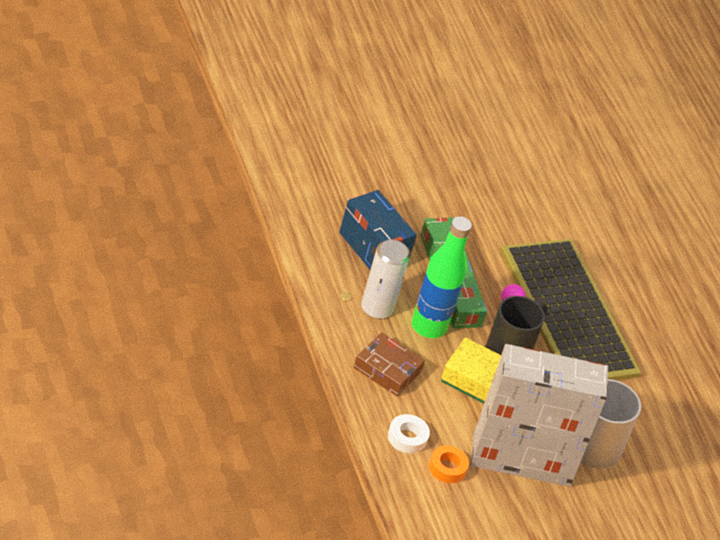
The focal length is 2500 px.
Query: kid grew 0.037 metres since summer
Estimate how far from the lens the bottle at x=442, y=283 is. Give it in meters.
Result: around 3.89 metres
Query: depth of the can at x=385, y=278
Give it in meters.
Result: around 3.91 metres
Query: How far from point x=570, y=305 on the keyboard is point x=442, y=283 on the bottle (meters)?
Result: around 0.28 metres
